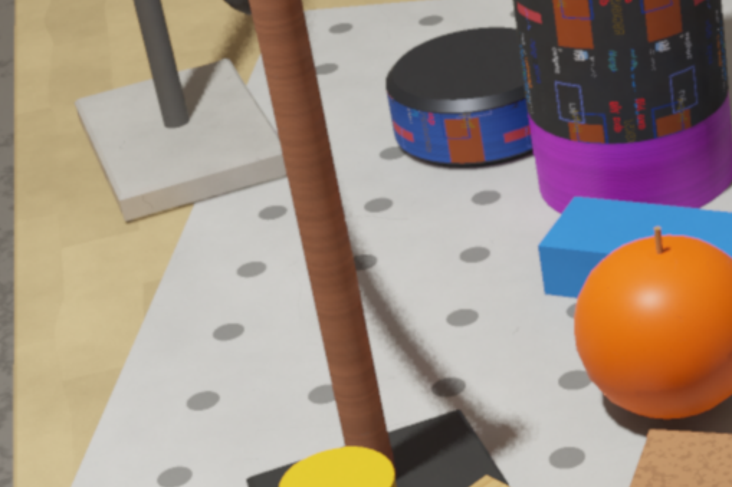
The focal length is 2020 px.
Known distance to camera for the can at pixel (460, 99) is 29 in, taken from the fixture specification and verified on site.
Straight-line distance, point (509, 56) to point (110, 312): 7 in.
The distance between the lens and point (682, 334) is 22 in.
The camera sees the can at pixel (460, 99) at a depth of 29 in.
